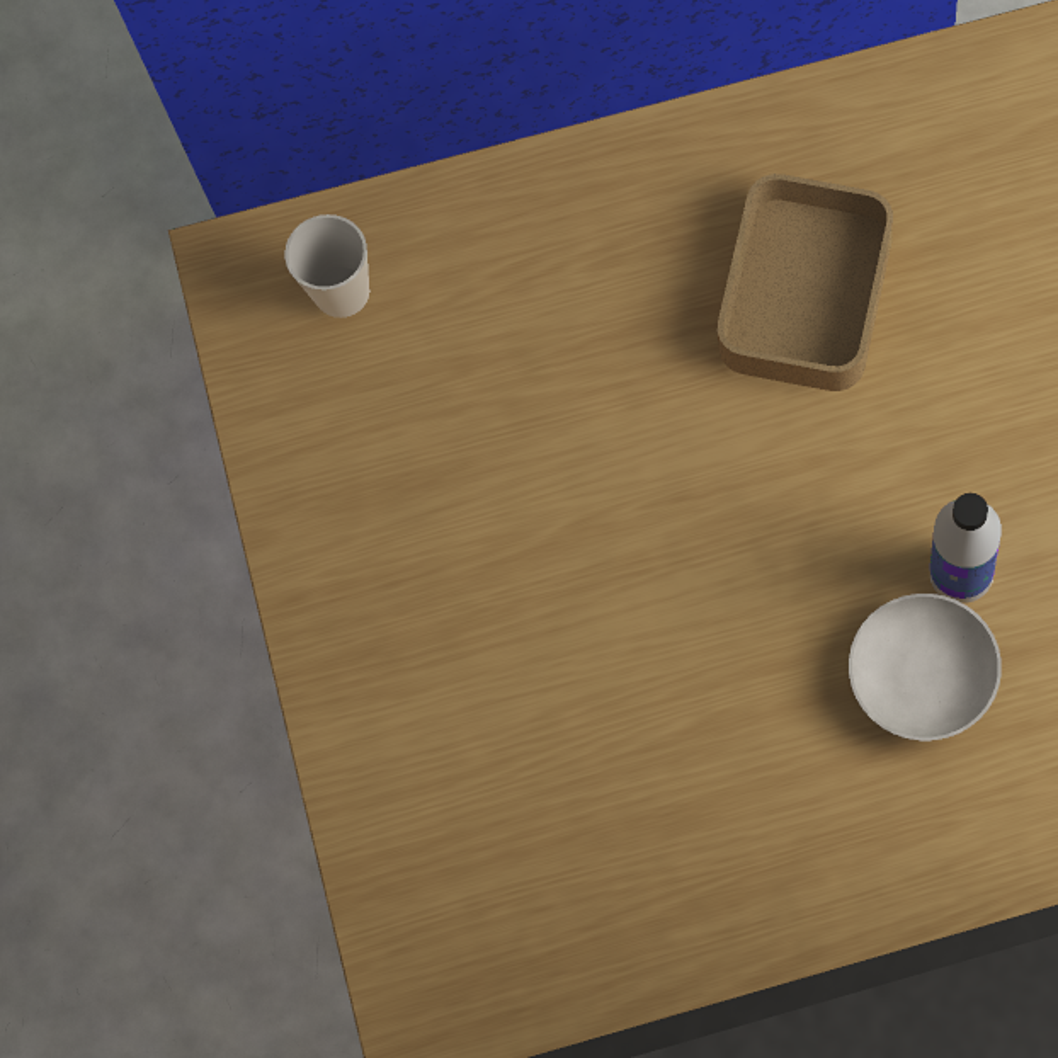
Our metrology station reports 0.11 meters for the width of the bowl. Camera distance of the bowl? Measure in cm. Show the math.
True size: about 11.0 cm (given)
Edges: (849, 666), (1001, 666)
Apparent size = 1001 - 849 = 152 px
Focal length: about 2910 px
Distance = focal length * true size / apparent size = 2910 * 11.0 / 152 = 210.6 cm
